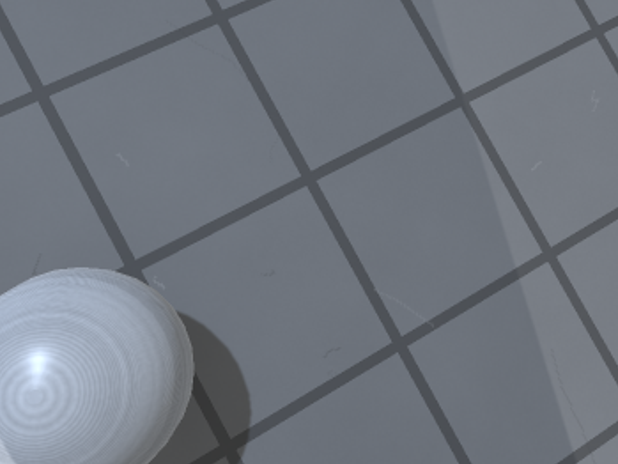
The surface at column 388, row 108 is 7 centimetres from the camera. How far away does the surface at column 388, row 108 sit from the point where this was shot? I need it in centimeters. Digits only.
7

